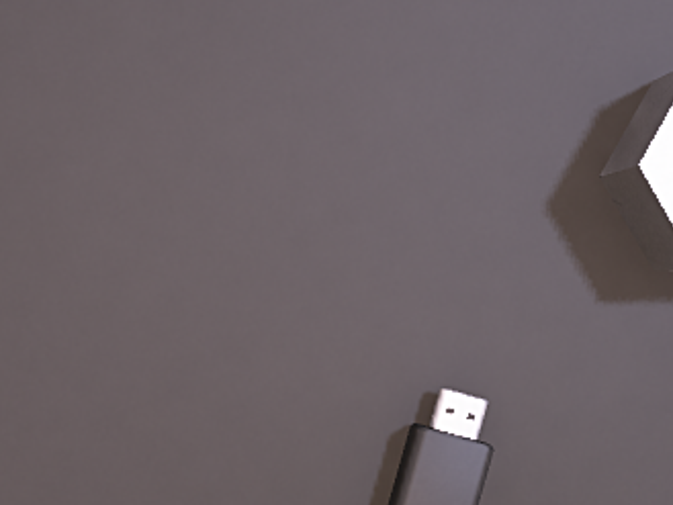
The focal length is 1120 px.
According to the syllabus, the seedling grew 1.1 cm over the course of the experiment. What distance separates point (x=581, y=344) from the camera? Approximately 19.5 cm.
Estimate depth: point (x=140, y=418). Approximately 18.5 cm.
